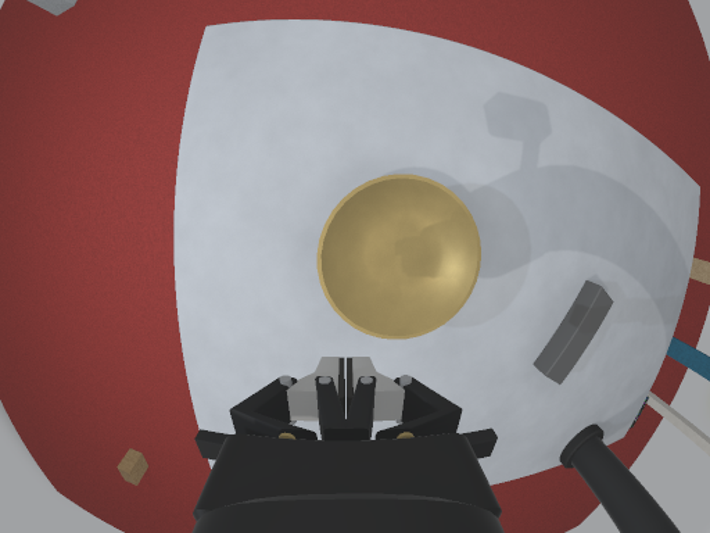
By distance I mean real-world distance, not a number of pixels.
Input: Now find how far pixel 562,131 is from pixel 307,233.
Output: ~26.4 cm.
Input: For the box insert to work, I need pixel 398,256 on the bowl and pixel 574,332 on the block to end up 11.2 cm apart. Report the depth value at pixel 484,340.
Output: ~25 cm.
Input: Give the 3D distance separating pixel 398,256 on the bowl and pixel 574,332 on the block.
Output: ~20.5 cm.
